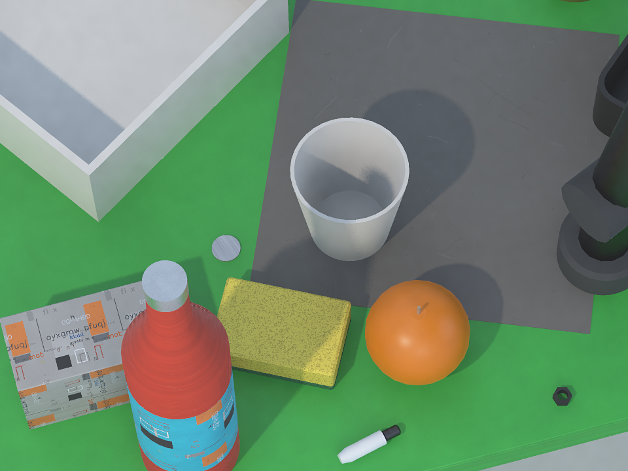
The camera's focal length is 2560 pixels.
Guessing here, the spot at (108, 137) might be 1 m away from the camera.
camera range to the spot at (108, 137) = 2.07 m
